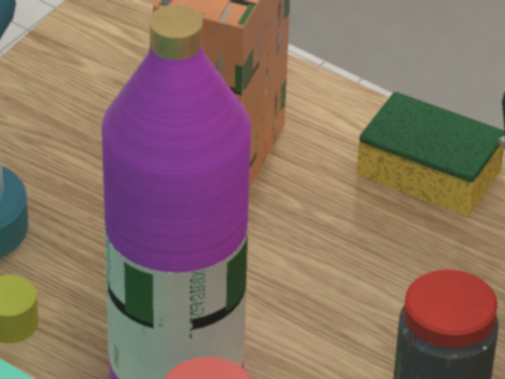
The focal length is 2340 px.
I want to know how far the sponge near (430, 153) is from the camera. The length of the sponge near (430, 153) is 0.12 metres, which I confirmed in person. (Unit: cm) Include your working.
Physical size = 12.0 cm (as stated)
Edge pixels: (366, 128), (496, 177)
Size in pixels = √((496 − 366)² + (177 − 128)²) = 139 px
Distance from the camera = focal length × physical size / size in pixels = 2340 × 12.0 / 139 = 202.0 cm
